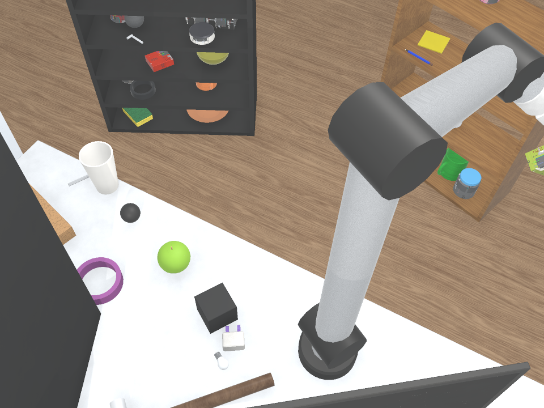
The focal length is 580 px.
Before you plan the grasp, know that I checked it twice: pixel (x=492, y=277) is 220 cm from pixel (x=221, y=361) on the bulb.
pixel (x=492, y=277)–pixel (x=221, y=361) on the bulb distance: 220 cm.
